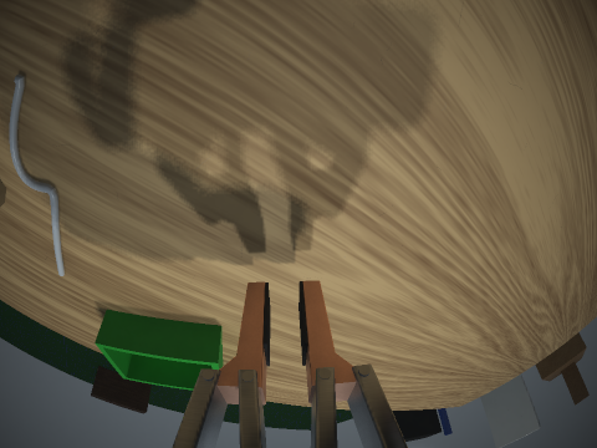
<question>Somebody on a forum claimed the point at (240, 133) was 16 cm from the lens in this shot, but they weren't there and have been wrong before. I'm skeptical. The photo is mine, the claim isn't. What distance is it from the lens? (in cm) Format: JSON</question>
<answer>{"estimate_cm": 11.9}</answer>
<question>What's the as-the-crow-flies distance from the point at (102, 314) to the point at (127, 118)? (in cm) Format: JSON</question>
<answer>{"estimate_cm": 18.4}</answer>
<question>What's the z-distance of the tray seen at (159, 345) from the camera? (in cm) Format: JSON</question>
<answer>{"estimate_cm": 18.5}</answer>
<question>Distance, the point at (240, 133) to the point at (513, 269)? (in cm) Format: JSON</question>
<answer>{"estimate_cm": 25.7}</answer>
